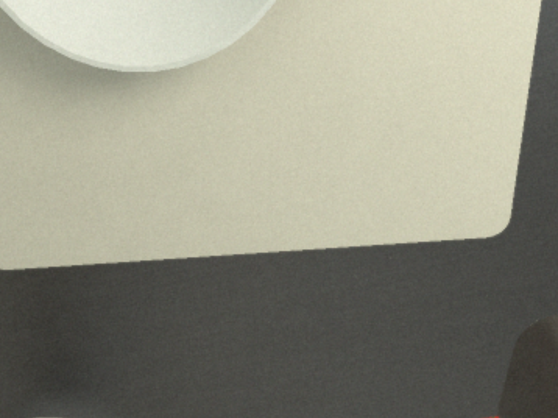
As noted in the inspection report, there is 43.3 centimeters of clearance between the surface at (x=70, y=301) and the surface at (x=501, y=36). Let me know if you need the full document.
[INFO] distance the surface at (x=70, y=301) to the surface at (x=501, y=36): 43.3 centimeters.
